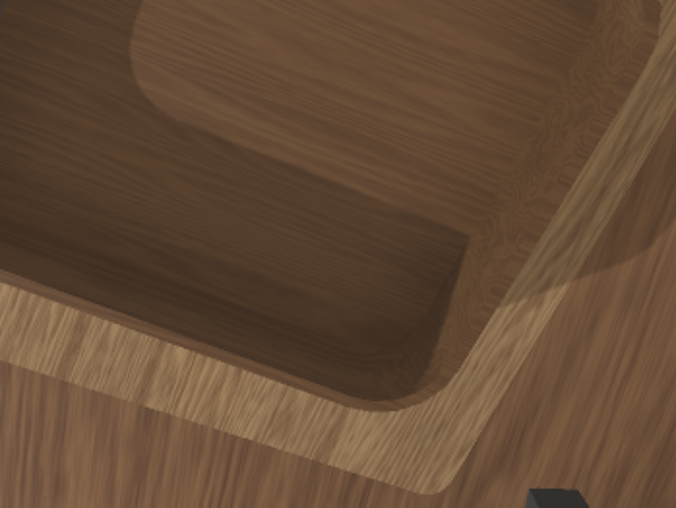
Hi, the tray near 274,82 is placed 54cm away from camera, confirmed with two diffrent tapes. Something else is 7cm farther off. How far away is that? 61cm
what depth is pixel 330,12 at 52.7cm
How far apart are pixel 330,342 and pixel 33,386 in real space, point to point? 19.3cm
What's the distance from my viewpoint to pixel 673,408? 67cm
